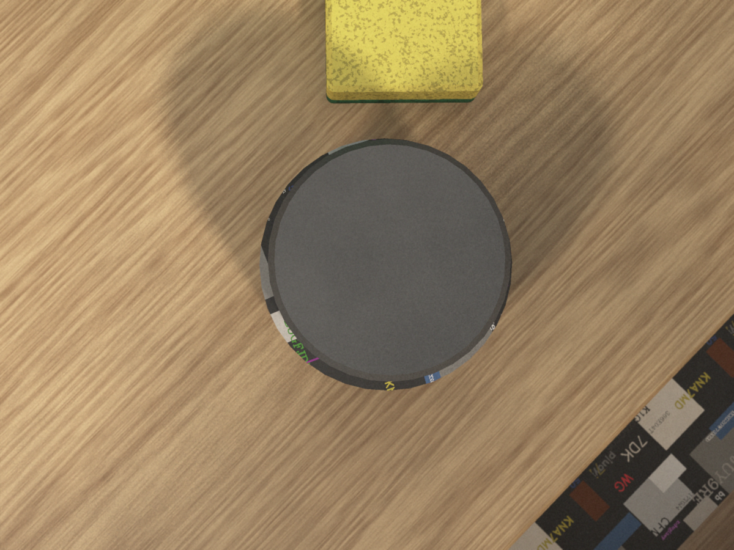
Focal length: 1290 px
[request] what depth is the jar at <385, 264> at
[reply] 39.1 cm
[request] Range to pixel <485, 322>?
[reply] 39.1 cm
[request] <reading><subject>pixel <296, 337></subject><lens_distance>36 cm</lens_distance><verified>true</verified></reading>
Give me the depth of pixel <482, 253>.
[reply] 36.2 cm
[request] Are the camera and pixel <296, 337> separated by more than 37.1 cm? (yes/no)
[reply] No
